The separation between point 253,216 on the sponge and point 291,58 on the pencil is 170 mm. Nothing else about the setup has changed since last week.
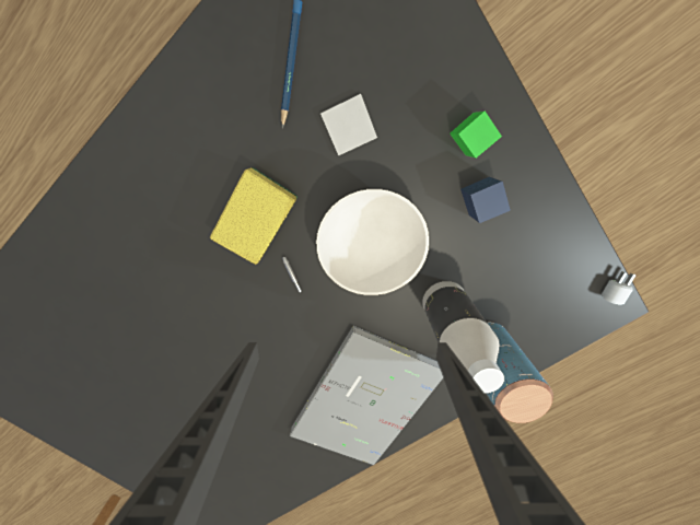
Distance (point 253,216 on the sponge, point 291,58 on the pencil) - 170 mm
